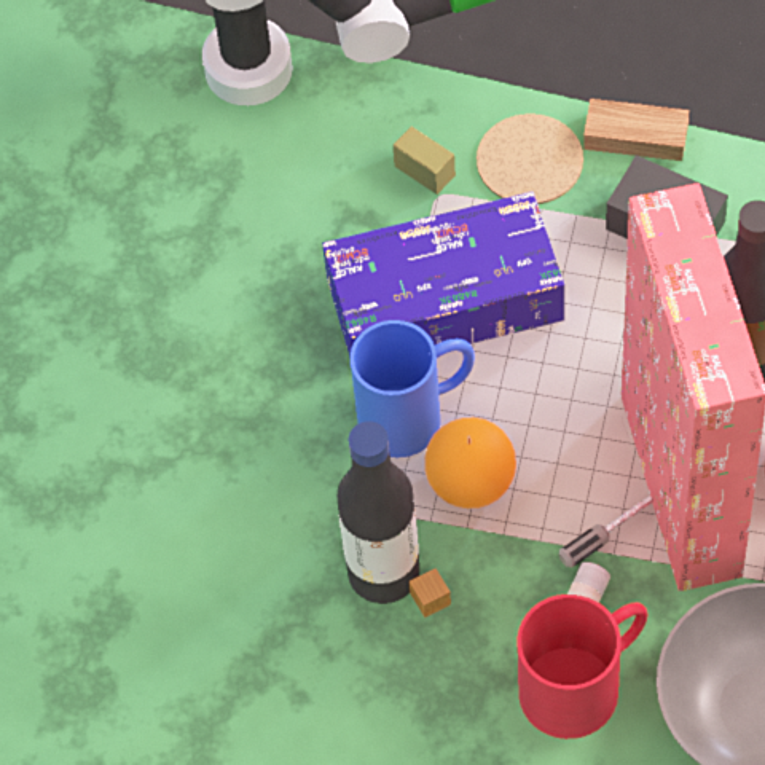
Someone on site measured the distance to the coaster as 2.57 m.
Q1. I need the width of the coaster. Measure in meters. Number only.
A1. 0.09

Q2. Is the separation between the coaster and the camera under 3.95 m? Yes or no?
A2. Yes.

